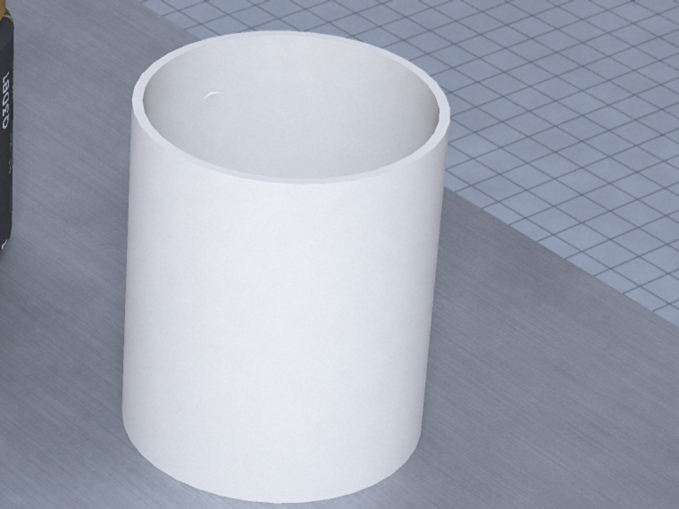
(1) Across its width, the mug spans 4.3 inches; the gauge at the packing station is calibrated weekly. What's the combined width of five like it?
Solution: 21.5 inches
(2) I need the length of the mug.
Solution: 6.8 inches
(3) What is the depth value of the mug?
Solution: 43.5 inches
